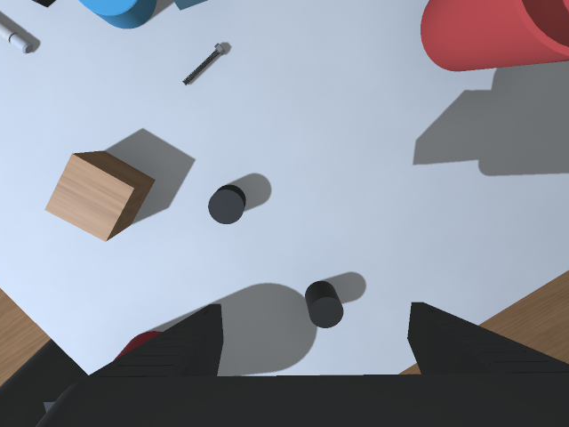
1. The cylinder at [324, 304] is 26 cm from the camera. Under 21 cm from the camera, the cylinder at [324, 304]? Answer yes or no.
no
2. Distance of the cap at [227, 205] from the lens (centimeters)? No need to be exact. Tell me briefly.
Depth: 24 cm.
